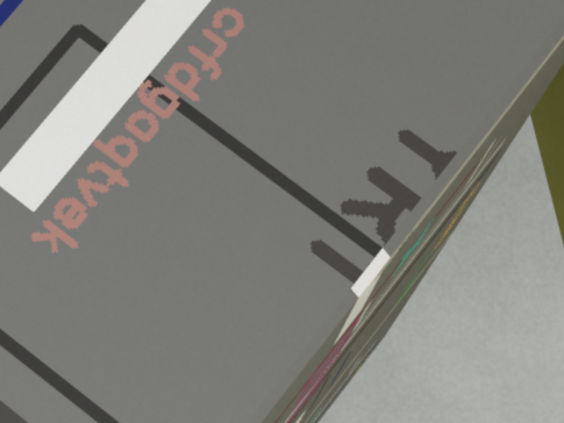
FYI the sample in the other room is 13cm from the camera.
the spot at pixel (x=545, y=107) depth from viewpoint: 30.7cm.
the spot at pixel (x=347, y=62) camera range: 13.4cm.
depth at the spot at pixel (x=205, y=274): 12.9cm.
